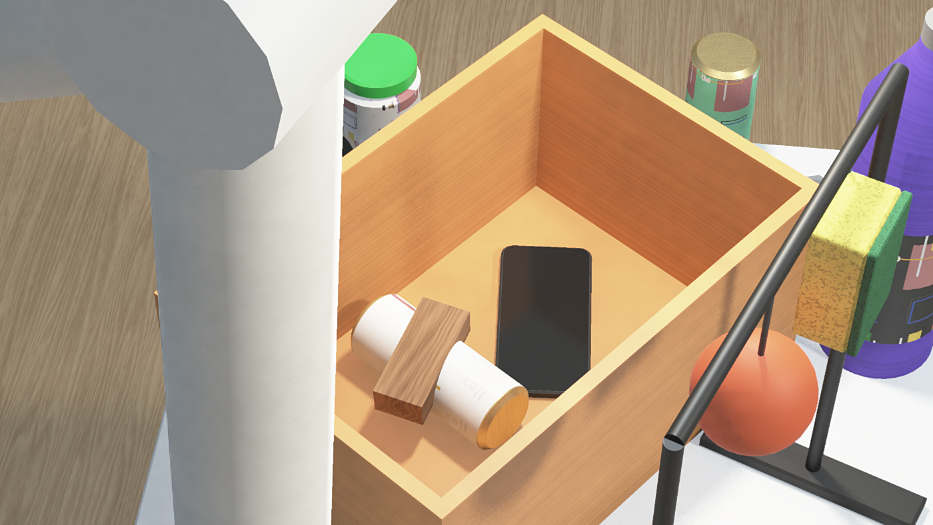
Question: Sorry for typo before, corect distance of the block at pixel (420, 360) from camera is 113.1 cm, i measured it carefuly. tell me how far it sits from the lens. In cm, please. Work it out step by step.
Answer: Distance from the camera = 113.1 cm (given)
No estimate is needed, so the answer is 113.1 cm.
